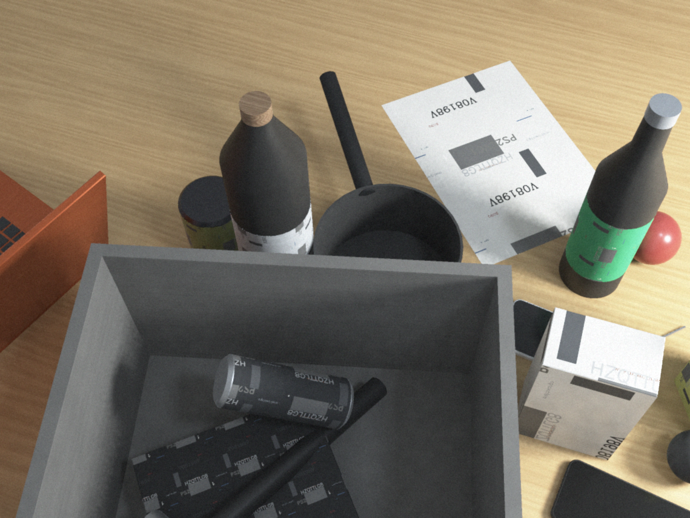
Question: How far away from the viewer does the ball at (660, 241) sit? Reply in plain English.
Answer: Roughly 986 millimeters from the viewpoint.

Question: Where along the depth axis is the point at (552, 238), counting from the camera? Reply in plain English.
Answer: Somewhere near 1059 millimeters.

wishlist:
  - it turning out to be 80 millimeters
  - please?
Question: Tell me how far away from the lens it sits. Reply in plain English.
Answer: Roughly 1059 millimeters.

